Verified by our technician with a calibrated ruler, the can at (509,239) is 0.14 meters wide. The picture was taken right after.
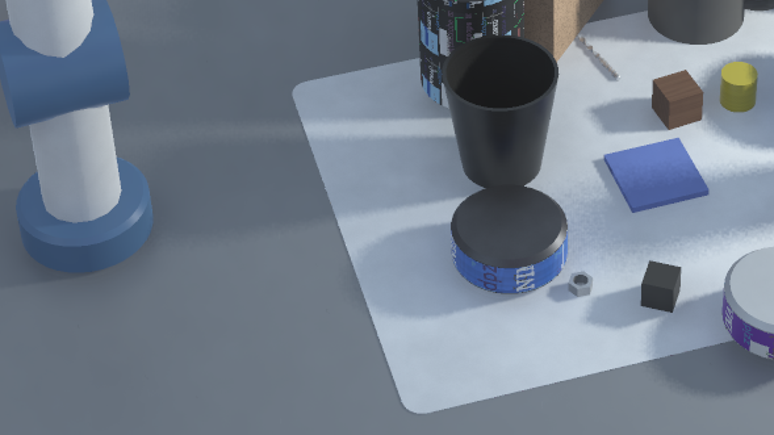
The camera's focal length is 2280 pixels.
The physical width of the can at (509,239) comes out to 0.14 meters.
